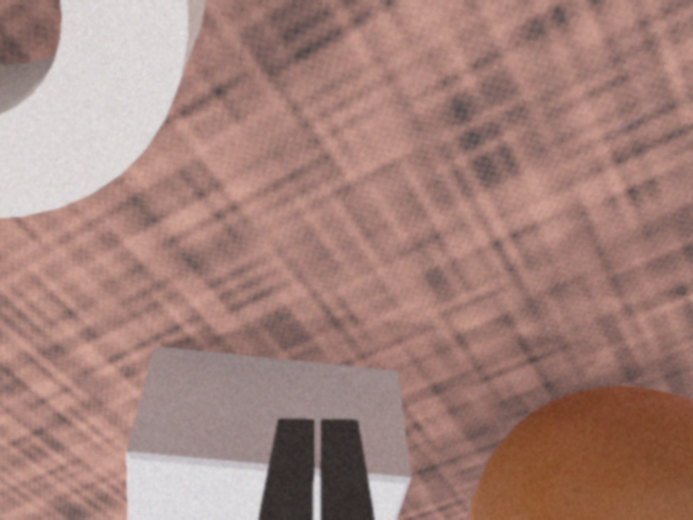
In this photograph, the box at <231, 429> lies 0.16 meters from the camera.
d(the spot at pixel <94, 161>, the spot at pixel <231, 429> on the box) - 0.07 meters.
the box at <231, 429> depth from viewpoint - 0.16 meters.
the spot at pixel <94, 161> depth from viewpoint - 0.119 meters.
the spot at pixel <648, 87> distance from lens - 0.142 meters.
